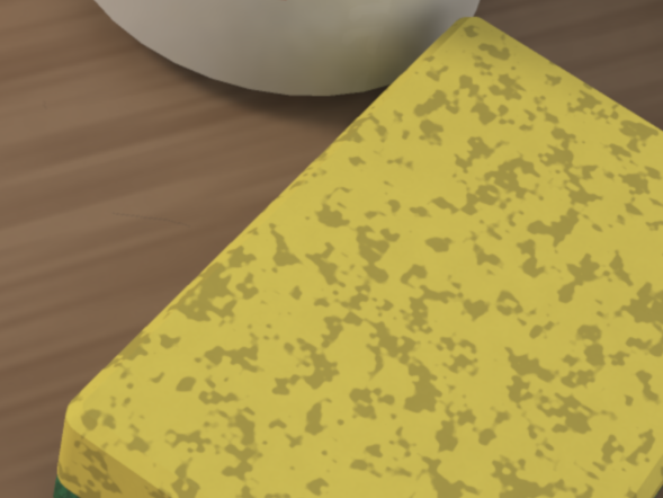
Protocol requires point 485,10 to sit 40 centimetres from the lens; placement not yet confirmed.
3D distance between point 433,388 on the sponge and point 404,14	7.6 centimetres
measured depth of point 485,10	35.9 centimetres
